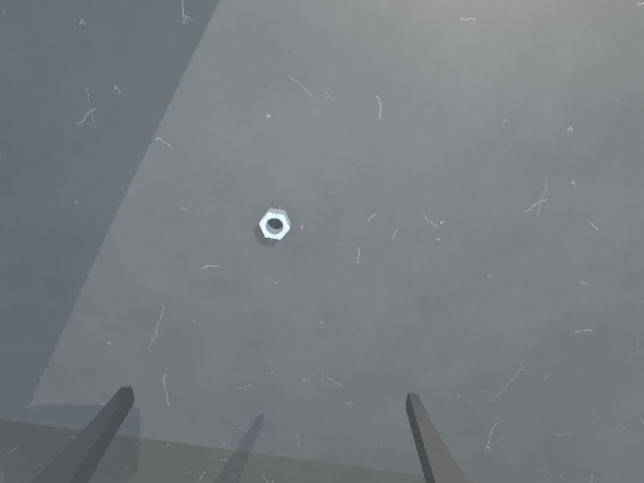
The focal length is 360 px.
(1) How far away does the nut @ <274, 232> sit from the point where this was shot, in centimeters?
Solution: Roughly 22.3 centimeters.
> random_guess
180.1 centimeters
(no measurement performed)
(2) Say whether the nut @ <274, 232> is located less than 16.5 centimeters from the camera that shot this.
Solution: No.
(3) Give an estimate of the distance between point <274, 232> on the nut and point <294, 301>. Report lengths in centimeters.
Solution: Roughly 5.4 centimeters.
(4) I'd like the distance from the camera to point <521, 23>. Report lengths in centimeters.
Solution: Roughly 18.3 centimeters.
